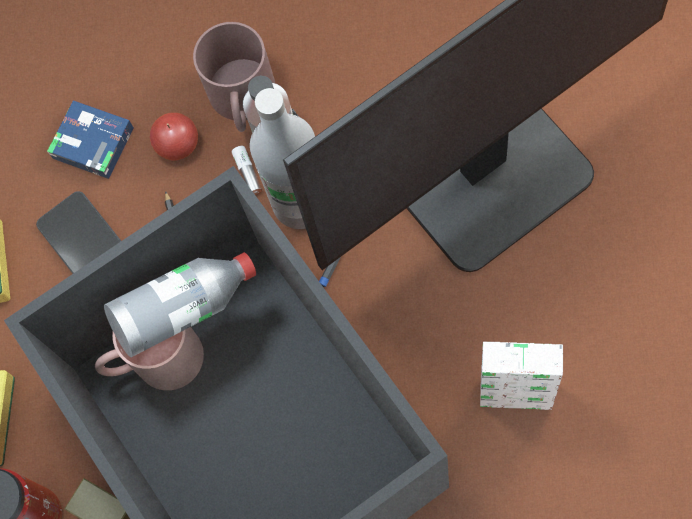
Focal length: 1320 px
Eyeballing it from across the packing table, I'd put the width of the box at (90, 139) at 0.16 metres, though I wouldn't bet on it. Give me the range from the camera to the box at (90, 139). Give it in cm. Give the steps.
Actual span ≈ 8.8 cm
Edges: (59, 127), (121, 150)
Span in pixels = √((121 - 59)² + (150 - 127)²) = 66 px
Depth = focal length · actual span / span in pixels = 1320 · 8.8 / 66 = 176.0 cm
